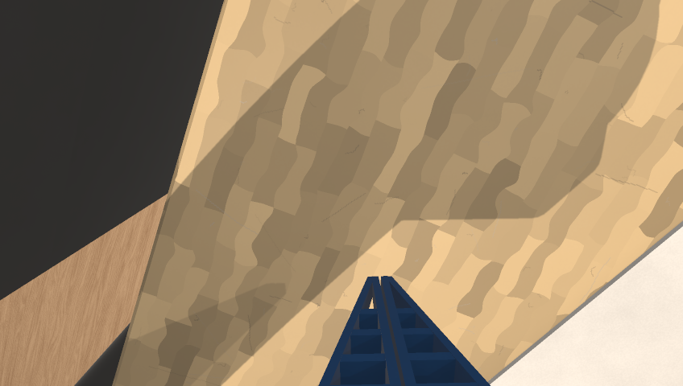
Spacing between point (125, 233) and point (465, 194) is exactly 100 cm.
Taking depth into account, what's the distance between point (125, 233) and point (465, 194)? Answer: Based on your figure, 100 cm.
